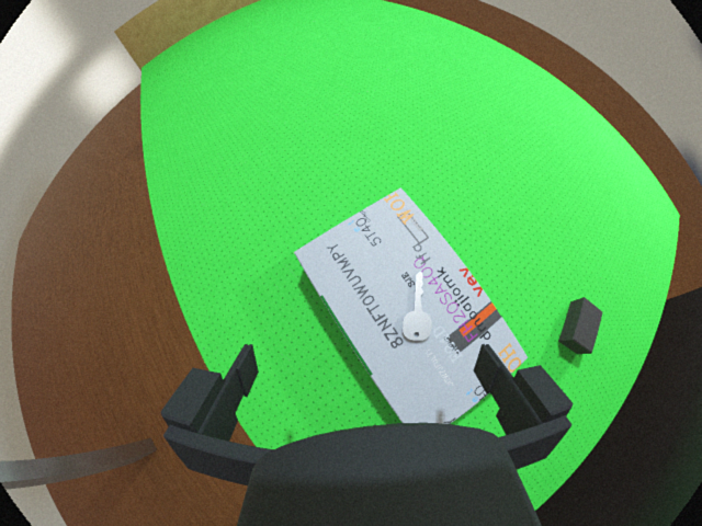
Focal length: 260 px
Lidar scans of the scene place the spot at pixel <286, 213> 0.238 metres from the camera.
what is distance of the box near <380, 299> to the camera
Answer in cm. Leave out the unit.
17.1
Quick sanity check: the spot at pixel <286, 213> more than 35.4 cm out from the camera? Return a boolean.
False
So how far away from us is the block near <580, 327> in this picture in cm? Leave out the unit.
15.3
